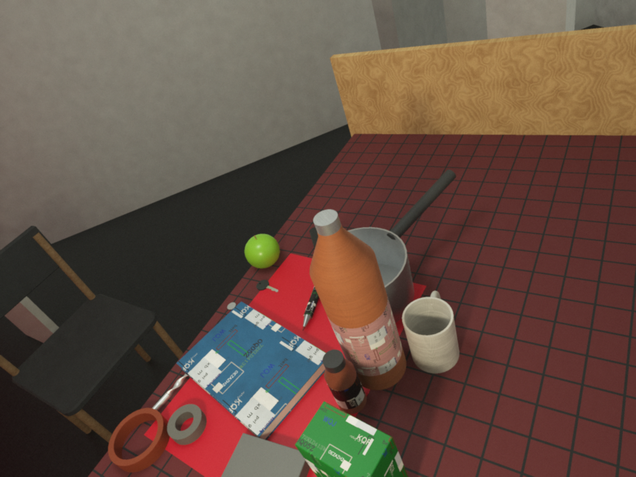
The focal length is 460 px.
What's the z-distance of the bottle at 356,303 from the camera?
22.8 inches

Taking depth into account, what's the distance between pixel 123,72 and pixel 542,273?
111.6 inches

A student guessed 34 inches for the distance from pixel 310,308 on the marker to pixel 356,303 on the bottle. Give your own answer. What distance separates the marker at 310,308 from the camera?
33.4 inches

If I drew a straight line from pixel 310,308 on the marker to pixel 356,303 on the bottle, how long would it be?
11.1 inches

